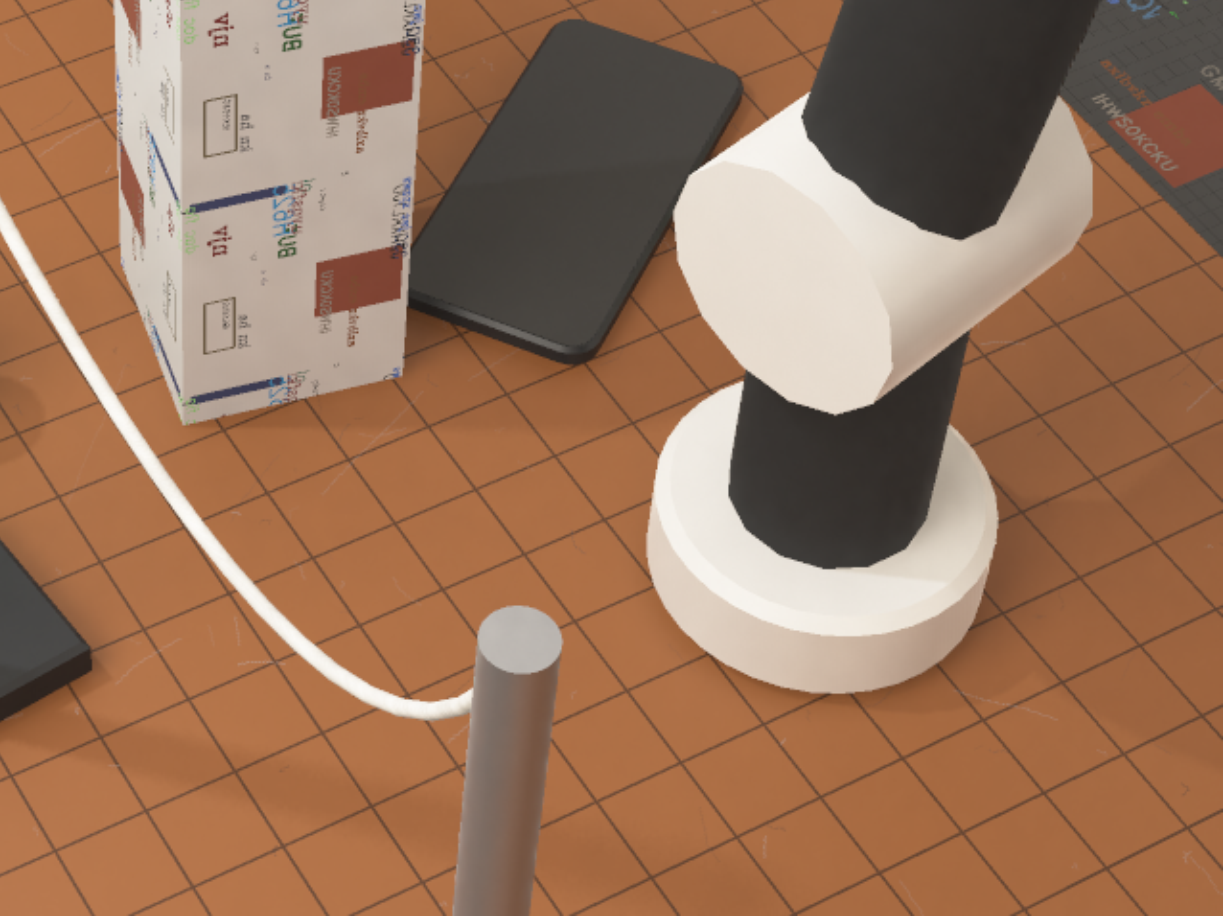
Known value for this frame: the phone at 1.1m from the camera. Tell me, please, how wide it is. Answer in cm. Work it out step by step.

Distance ~ 110.0 cm (from the question)
Edge pixels: (481, 138), (659, 240)
Apparent size = sqrt((659 - 481)**2 + (240 - 138)**2) = 205 px
Focal length ~ 3490 px
Actual size = distance * apparent size / focal length = 110.0 * 205 / 3490 = 6.5 cm
